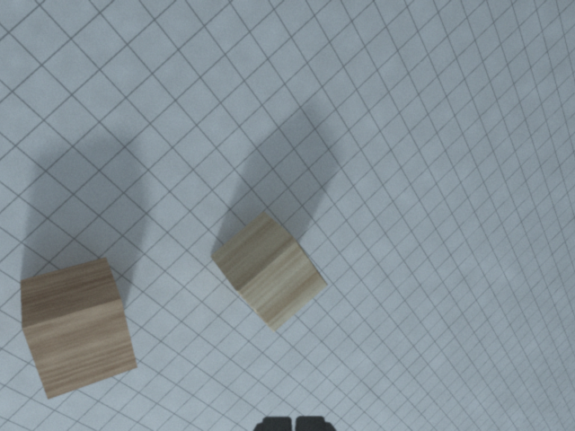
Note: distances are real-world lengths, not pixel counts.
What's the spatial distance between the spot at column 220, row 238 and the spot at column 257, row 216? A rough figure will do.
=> 2 centimetres
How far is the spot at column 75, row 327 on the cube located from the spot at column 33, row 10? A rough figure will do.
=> 11 centimetres
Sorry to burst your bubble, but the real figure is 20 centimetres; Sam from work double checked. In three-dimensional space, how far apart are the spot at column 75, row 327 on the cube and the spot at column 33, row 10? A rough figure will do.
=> 20 centimetres
